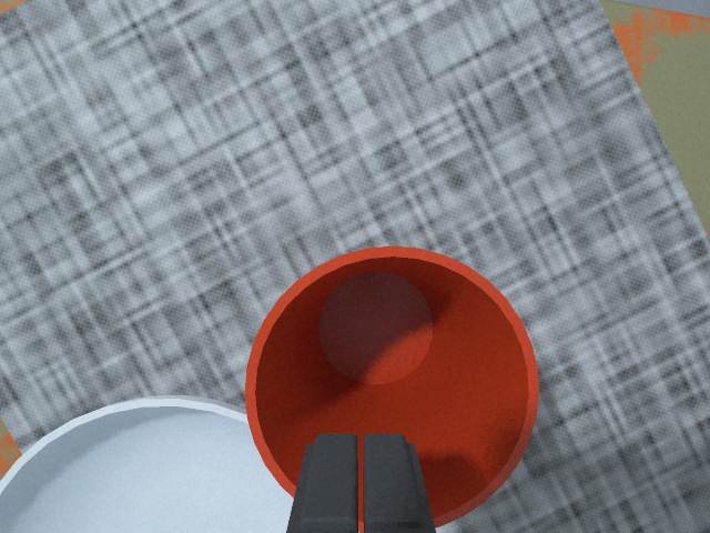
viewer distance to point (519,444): 162 mm
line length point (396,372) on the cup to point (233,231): 100 mm
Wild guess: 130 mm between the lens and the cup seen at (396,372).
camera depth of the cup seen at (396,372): 262 mm
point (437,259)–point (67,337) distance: 193 mm
